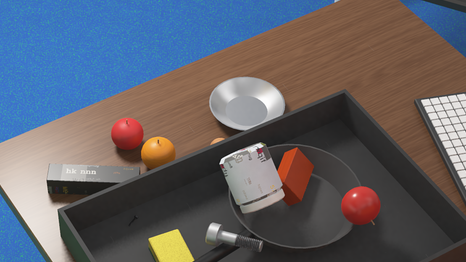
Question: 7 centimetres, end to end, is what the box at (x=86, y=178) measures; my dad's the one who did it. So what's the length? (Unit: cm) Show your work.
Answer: True span ≈ 7.0 cm (given)
No estimate is needed, so the answer is 7.0 cm.
